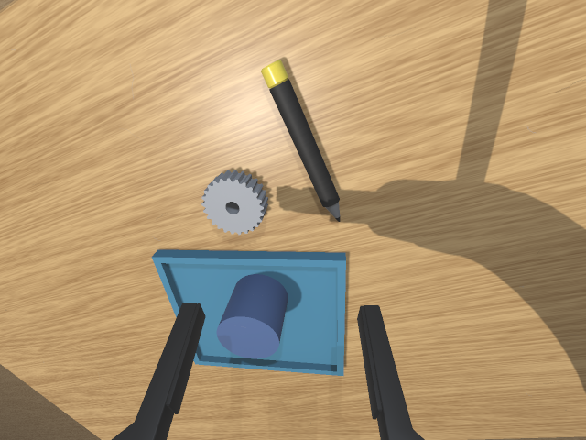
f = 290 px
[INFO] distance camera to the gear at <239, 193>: 0.194 metres.
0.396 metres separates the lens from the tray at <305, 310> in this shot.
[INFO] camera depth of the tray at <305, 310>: 0.396 metres.
